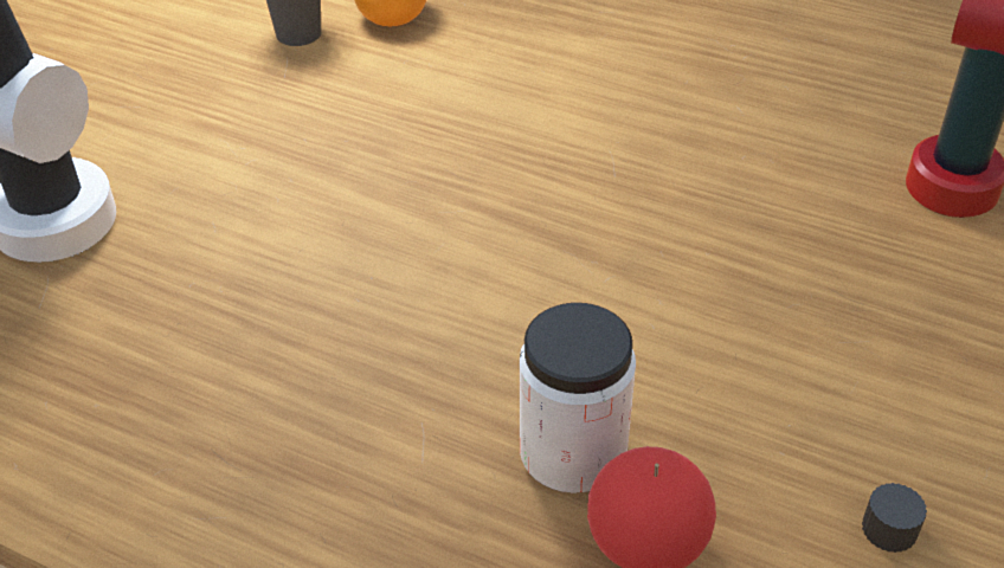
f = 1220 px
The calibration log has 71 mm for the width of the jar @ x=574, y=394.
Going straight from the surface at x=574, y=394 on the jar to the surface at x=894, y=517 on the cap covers 222 mm.
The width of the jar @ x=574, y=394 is 71 mm.
